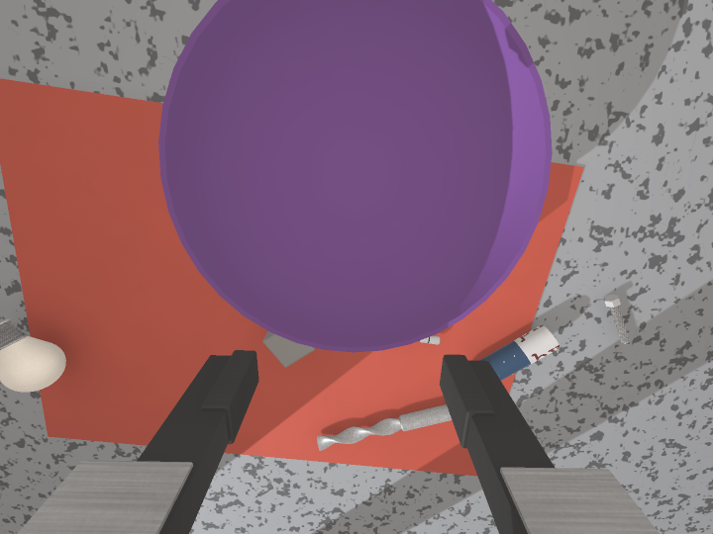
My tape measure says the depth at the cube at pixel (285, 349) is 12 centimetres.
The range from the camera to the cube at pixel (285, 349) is 12 centimetres.
